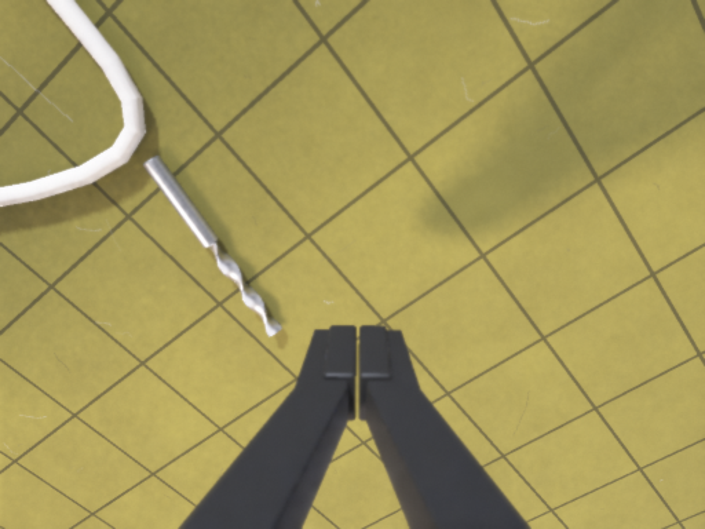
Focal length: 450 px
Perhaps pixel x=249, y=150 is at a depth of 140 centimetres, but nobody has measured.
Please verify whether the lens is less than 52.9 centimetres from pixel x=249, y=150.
Yes.
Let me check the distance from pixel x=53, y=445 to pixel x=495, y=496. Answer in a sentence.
The straight-line distance between pixel x=53, y=445 and pixel x=495, y=496 is 20 centimetres.
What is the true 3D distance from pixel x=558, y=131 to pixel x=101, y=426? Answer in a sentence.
As the crow flies, pixel x=558, y=131 to pixel x=101, y=426 is 20.7 centimetres.
